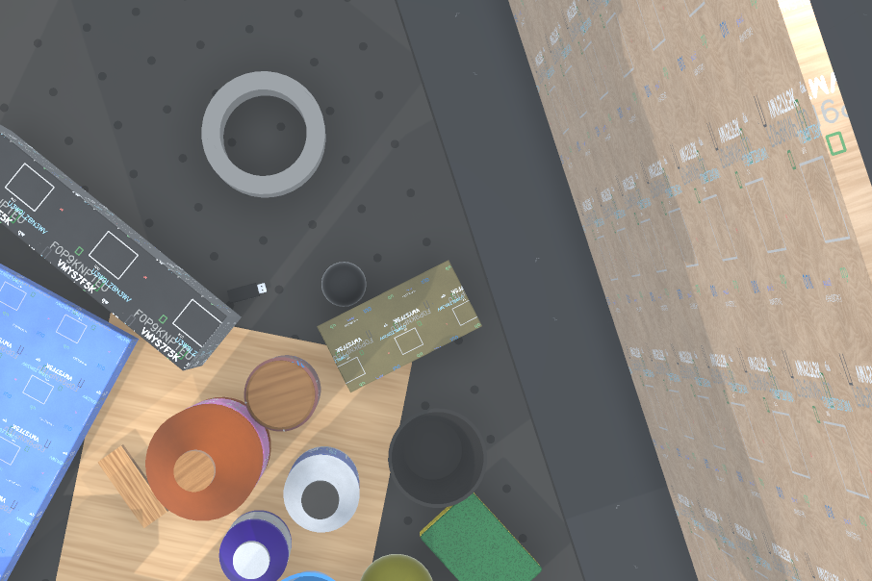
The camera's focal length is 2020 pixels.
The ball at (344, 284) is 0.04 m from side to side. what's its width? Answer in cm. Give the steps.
Real span = 4.0 cm (given)
No estimate is needed, so the answer is 4.0 cm.
